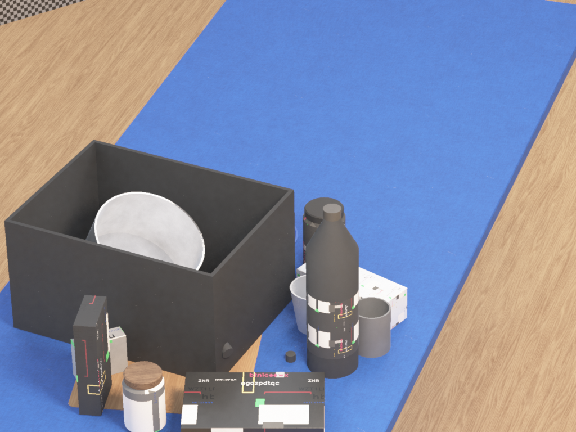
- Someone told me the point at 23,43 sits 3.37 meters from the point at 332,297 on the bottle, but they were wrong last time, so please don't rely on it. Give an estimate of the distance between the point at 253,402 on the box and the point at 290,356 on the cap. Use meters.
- Around 0.21 meters
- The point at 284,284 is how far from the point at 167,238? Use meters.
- Around 0.23 meters
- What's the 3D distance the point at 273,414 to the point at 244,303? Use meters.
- Around 0.27 meters
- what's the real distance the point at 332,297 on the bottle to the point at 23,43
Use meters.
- Around 3.29 meters
